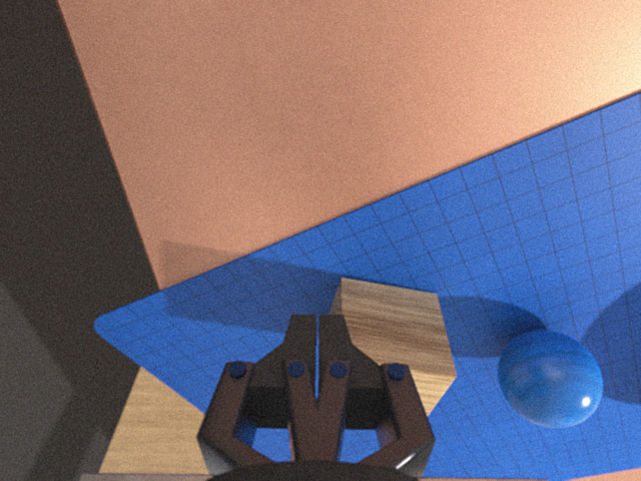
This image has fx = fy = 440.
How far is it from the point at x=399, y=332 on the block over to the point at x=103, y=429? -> Around 0.516 meters.
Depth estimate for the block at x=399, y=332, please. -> Around 0.174 meters.
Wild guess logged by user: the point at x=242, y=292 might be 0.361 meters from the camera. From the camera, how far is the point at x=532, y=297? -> Around 0.198 meters.
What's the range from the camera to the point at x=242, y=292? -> Around 0.2 meters.
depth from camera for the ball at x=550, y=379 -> Around 0.182 meters.
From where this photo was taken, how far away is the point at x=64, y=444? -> Around 0.463 meters.
